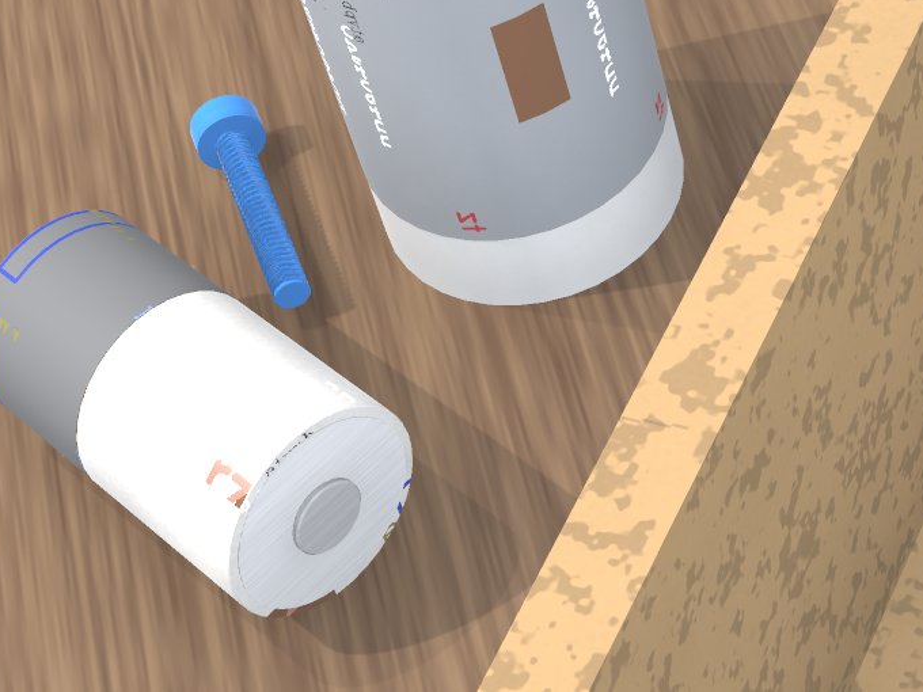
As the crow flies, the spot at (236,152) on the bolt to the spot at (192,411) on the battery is 7 centimetres.
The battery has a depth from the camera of 38 centimetres.
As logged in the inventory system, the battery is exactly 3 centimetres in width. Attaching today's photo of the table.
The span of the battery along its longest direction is 6 centimetres.
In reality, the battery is 3 centimetres wide.
